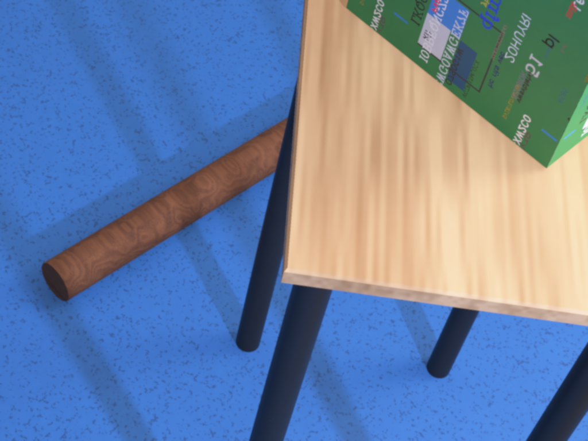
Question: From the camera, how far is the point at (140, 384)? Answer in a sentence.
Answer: The z-distance from the camera to the point at (140, 384) is 0.718m.

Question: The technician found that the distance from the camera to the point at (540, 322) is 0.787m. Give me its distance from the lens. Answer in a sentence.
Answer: The z-distance from the camera to the point at (540, 322) is 0.787m.

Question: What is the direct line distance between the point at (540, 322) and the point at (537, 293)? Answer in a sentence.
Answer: Going straight from the point at (540, 322) to the point at (537, 293) covers 0.362m.

